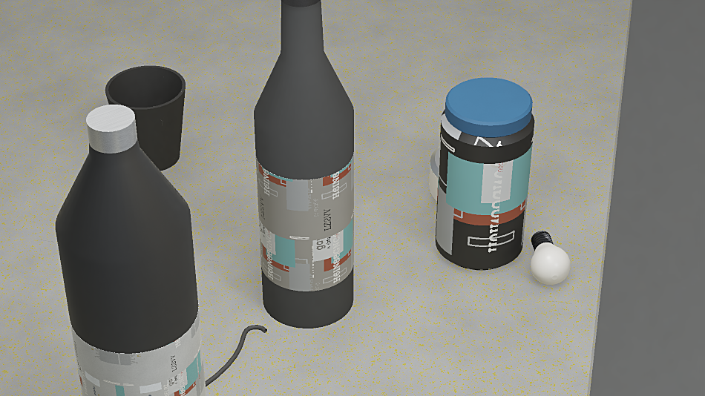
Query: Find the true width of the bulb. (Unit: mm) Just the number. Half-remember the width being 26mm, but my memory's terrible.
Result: 29
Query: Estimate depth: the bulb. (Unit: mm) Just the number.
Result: 1249
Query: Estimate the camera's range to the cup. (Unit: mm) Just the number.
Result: 1373
